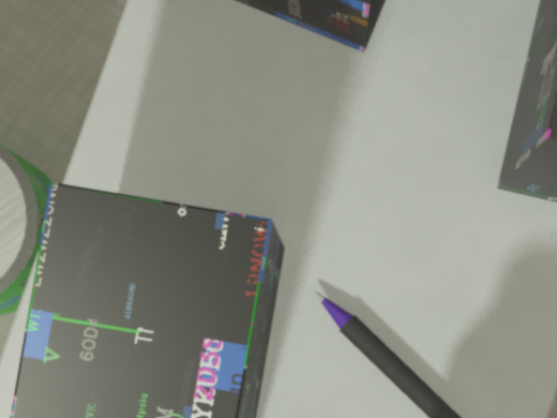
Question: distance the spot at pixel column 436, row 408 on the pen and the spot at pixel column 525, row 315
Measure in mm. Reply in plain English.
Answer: Looks like 48 millimeters.

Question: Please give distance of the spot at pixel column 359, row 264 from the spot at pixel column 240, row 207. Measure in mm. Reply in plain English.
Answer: Around 49 millimeters, point to point.

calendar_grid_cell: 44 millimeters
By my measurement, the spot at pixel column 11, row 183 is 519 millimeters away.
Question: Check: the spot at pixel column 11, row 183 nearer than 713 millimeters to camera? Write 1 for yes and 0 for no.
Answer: 1

